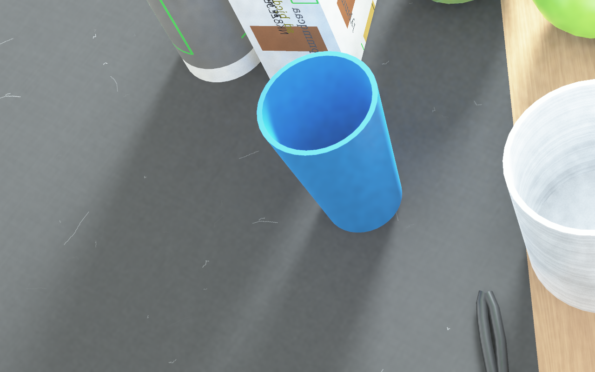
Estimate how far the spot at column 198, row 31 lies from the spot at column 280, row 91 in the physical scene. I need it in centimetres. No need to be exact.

~12 cm

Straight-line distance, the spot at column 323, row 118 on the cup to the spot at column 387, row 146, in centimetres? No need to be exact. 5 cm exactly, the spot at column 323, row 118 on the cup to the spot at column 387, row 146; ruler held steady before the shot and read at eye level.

5 cm

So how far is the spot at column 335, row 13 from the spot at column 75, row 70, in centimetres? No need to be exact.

~22 cm

